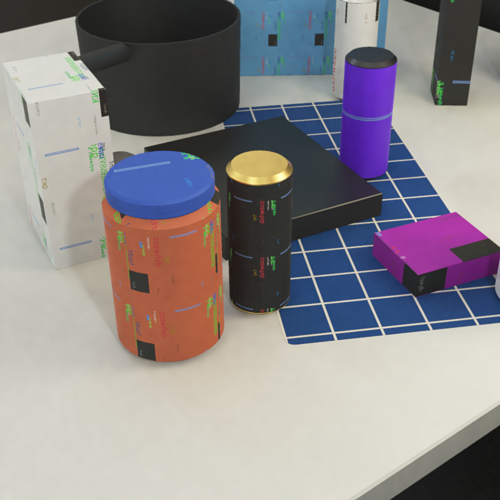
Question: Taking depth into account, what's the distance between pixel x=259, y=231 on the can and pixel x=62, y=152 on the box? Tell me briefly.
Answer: ~19 cm

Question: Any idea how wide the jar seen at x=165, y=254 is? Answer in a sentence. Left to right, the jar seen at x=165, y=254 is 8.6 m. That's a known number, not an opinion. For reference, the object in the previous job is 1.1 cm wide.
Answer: It looks closer to 8.6 cm, so I'd double-check that 8.6 m.

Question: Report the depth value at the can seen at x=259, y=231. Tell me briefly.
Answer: About 67.5 cm.

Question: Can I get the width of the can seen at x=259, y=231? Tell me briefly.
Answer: 5.2 cm

